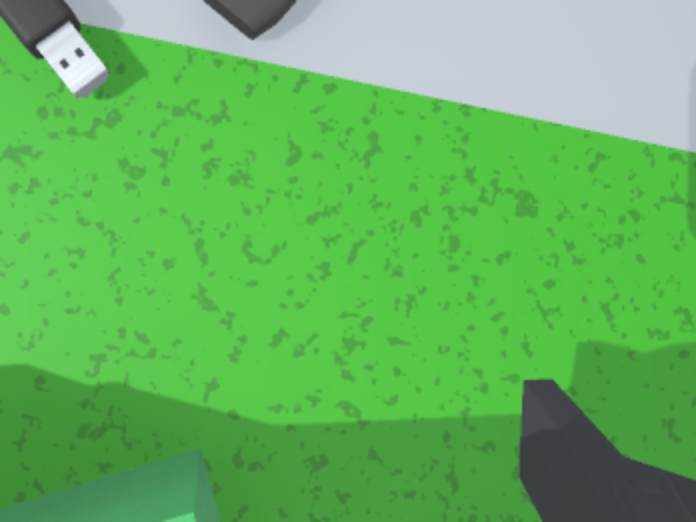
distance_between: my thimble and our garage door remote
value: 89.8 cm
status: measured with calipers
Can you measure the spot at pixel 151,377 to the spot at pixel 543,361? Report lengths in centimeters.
About 8 cm.
